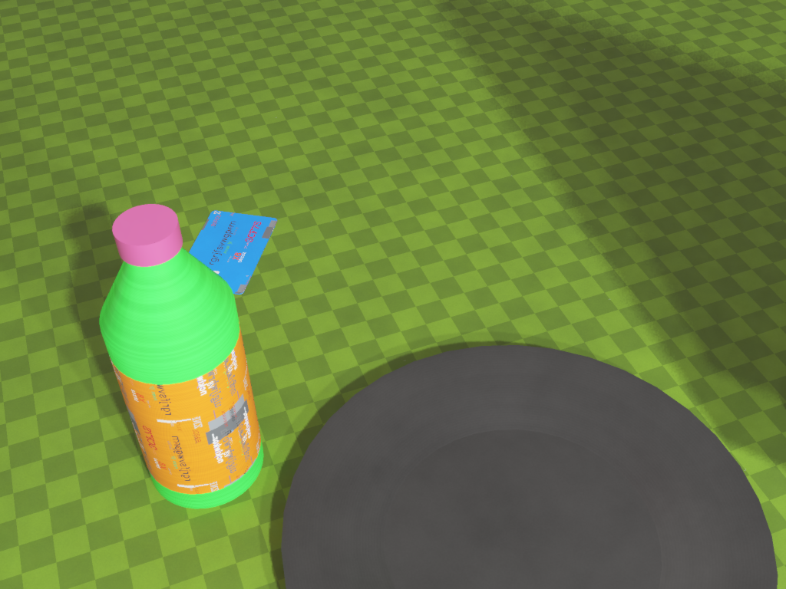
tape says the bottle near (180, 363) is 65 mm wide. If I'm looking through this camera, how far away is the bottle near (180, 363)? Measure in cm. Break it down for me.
Physical size = 6.5 cm (your figure)
Endpoints: (116, 376), (241, 334)
Size in the image = √((241 - 116)² + (376 - 334)²) = 132 px
Focal length ≈ 930 px
Distance = focal length × physical size / size in the image = 930 × 6.5 / 132 = 45.8 cm
